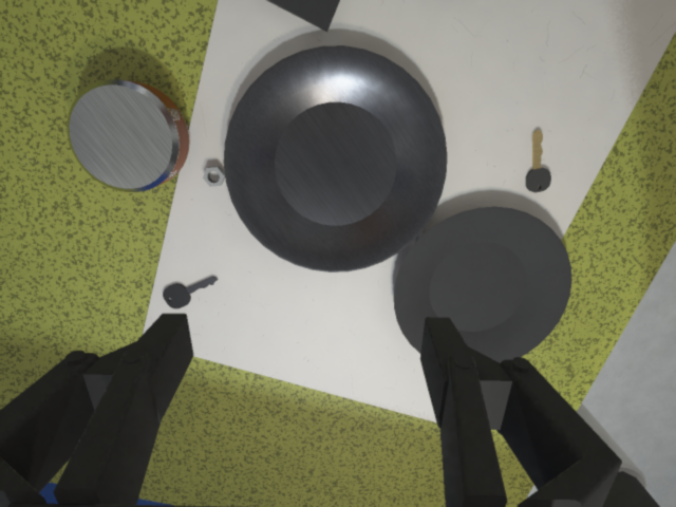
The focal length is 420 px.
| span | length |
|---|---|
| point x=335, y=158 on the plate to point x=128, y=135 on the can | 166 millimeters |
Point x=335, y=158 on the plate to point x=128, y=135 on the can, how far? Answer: Straight line: 166 millimeters.
